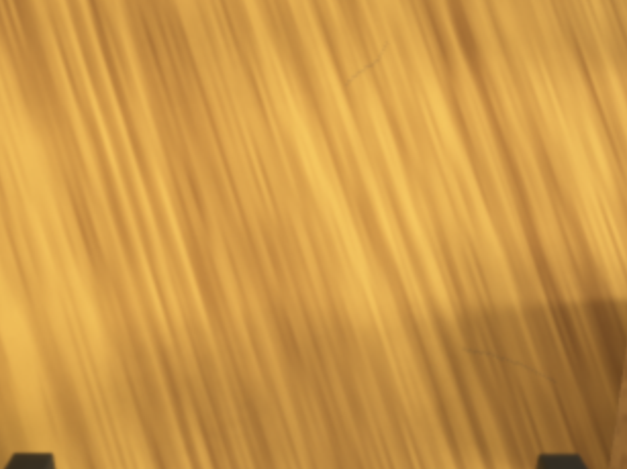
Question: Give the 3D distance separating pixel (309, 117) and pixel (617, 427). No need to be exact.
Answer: Around 10cm.

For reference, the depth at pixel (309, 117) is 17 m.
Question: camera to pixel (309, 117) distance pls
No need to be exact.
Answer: 17 m can't be right. It looks like about 17cm.

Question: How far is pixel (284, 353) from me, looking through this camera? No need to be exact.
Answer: Around 16cm.

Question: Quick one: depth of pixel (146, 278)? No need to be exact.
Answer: Around 16cm.

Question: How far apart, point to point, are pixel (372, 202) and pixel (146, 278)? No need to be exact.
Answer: Around 5cm.

